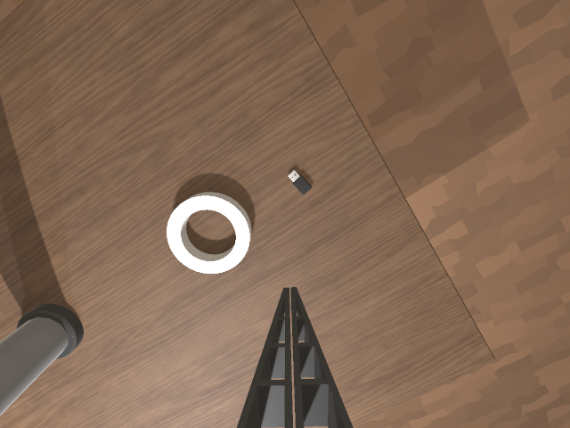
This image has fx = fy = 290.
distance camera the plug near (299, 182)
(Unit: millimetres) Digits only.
397

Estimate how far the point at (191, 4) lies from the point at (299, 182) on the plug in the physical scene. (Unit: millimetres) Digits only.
250

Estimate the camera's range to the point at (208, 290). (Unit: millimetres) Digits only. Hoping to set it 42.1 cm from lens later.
450

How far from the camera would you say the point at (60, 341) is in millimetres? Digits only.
429

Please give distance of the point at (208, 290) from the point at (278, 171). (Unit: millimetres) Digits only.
214

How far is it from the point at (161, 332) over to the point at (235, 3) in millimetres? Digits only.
481

